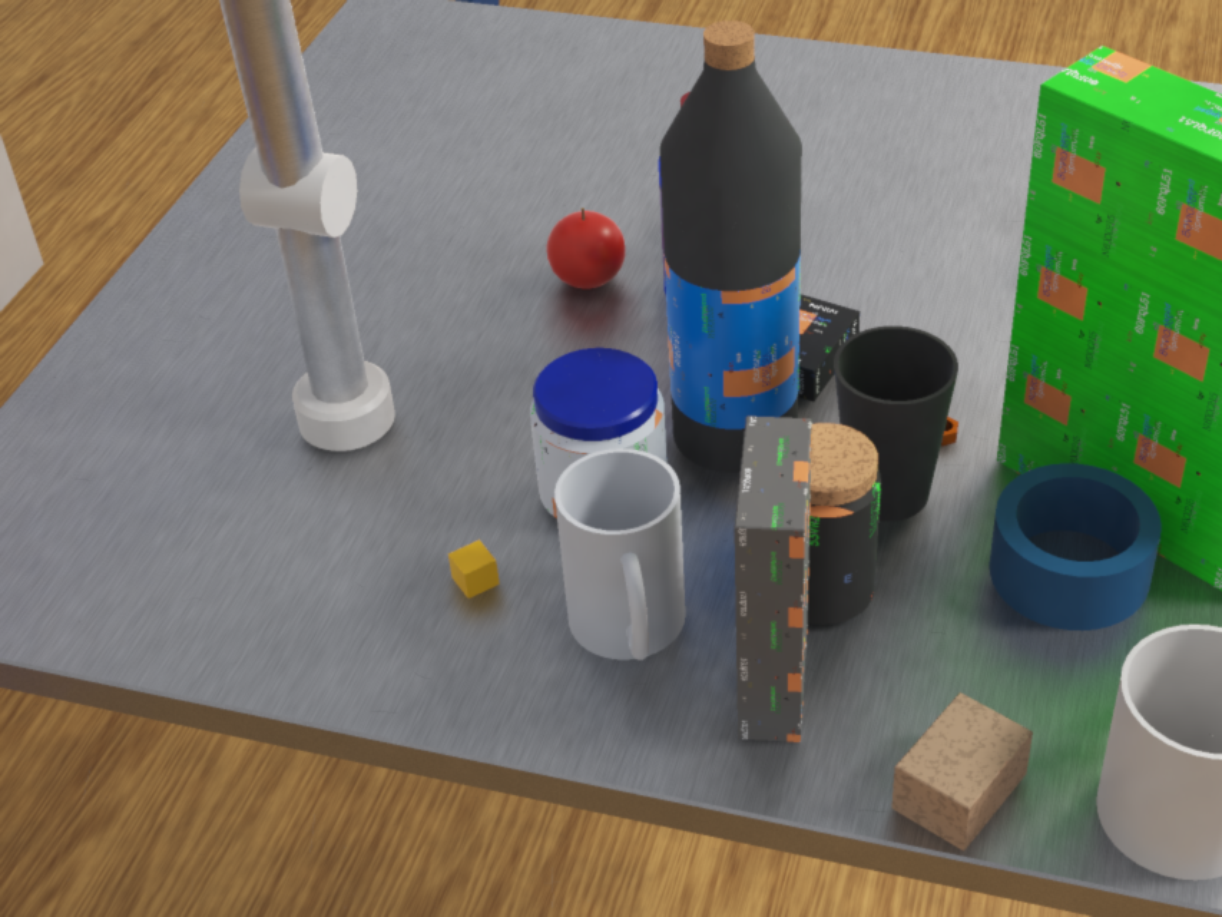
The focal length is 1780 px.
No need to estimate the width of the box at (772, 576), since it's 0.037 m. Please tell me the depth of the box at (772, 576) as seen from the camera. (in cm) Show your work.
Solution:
Actual span = 3.7 cm (your figure)
Edge pixels: (735, 578), (807, 580)
Span in pixels = sqrt((807 - 735)^2 + (580 - 578)^2) = 72 px
Distance = focal length * actual span / span in pixels = 1780 * 3.7 / 72 = 91.5 cm
